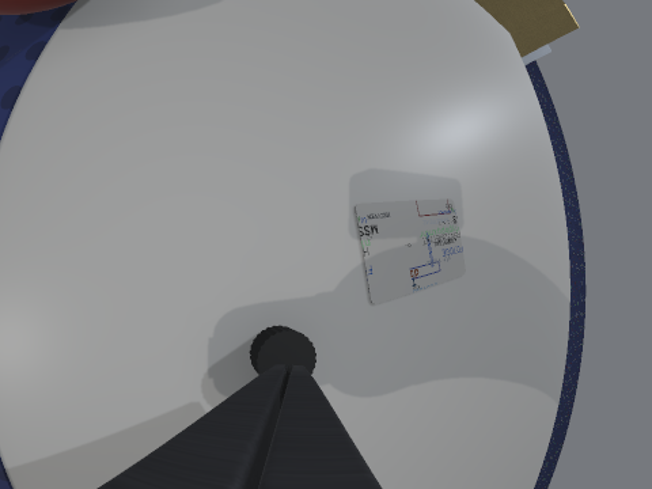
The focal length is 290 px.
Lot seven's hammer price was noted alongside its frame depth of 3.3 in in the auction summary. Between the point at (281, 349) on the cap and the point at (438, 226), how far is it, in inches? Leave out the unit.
5
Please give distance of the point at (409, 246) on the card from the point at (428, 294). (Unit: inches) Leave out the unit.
1.3
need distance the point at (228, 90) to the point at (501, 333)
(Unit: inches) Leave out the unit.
10.5
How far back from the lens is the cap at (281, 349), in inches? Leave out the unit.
4.3
